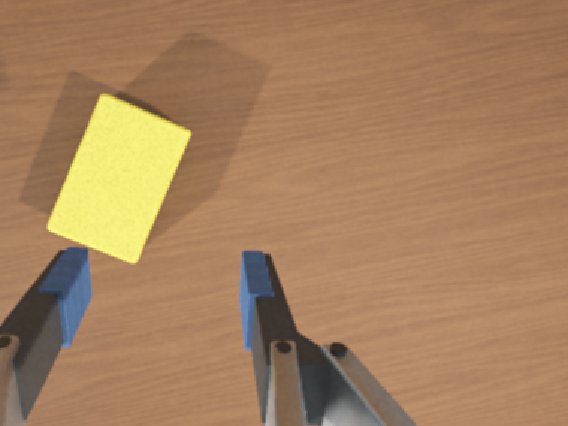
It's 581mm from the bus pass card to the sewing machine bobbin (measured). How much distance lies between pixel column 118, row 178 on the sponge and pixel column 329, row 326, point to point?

223mm

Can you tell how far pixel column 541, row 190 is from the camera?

421mm

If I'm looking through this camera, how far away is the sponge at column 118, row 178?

292mm

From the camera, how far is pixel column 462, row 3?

376mm

